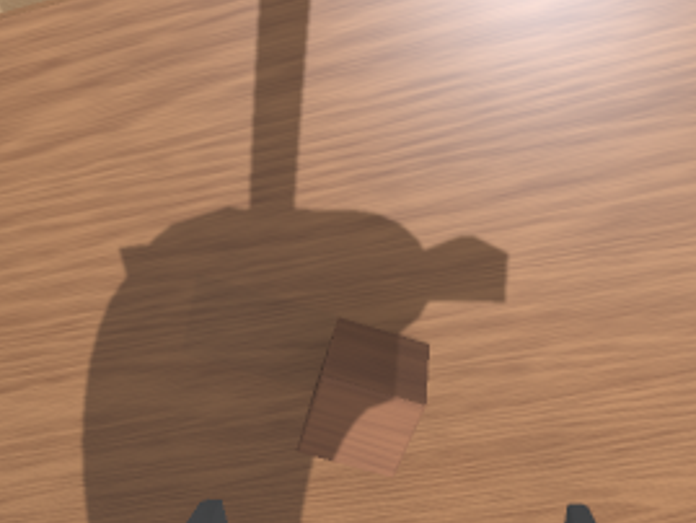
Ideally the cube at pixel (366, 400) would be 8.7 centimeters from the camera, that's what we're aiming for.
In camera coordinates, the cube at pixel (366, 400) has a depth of 26.4 centimeters.
